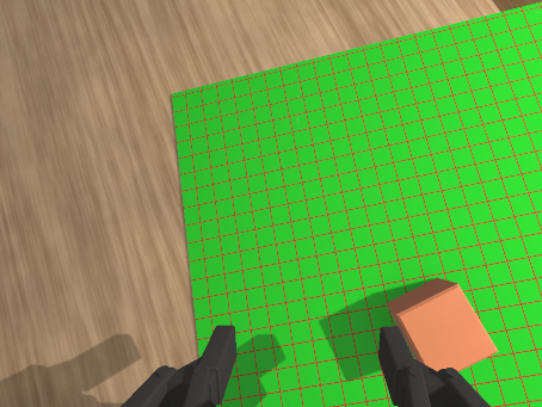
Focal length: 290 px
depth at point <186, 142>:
258 millimetres
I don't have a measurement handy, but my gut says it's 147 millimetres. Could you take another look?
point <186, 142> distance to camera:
258 millimetres
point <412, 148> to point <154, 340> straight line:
249 millimetres
